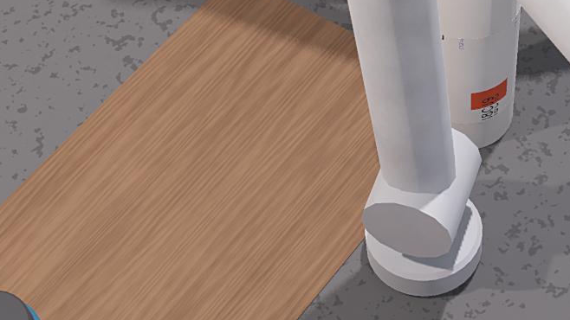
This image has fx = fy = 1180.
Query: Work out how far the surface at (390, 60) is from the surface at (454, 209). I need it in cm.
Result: 17.9 centimetres
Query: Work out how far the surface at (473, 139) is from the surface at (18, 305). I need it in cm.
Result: 42.9 centimetres
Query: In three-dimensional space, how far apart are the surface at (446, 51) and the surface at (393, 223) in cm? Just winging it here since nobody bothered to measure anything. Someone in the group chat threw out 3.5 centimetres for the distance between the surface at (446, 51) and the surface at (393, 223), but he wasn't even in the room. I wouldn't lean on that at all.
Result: 15.6 centimetres
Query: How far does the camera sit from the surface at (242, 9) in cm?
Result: 121.7 centimetres
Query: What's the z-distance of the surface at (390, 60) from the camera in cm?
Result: 78.7 centimetres
